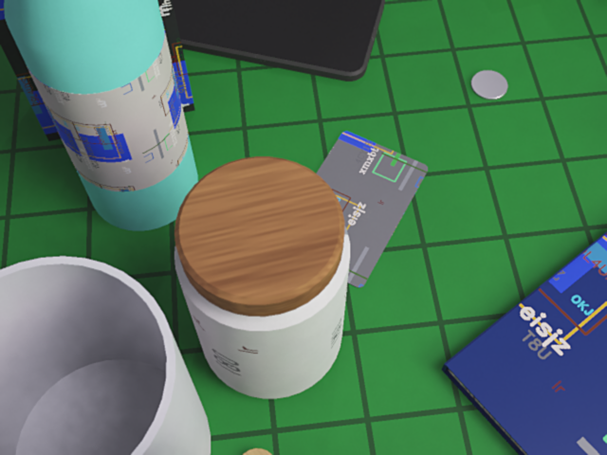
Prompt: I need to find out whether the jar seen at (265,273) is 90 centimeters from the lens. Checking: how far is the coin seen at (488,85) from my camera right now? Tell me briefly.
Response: Its depth is about 45.9 centimeters.

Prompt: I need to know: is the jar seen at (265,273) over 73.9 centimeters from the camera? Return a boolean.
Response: false

